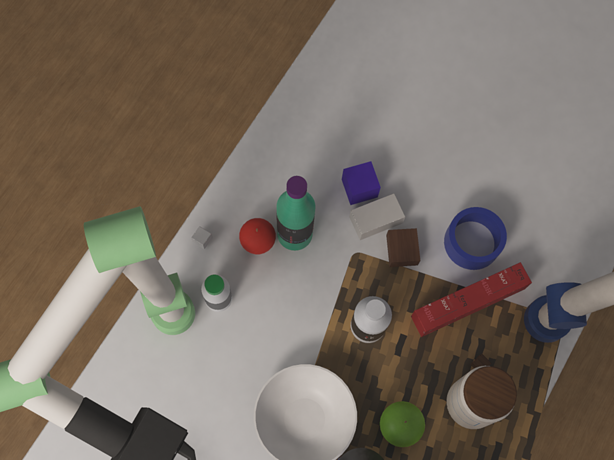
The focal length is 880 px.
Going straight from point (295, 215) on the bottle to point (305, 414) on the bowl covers 0.32 m.
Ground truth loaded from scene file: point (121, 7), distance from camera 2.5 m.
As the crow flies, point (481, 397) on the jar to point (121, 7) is 1.71 m.
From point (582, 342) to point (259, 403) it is 1.19 m.
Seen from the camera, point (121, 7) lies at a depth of 2.5 m.
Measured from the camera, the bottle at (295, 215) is 1.3 m away.
